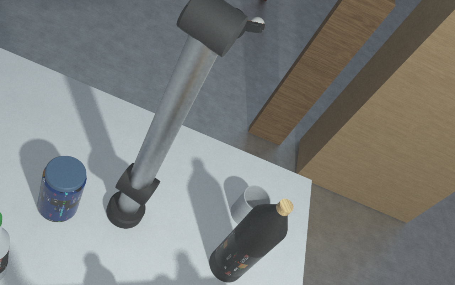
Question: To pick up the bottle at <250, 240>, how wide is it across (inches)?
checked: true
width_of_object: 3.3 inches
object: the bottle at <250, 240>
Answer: 3.3 inches

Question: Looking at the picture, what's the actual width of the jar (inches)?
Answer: ~3.3 inches

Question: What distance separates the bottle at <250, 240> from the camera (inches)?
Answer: ~37.9 inches

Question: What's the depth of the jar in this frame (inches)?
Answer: ~36.6 inches

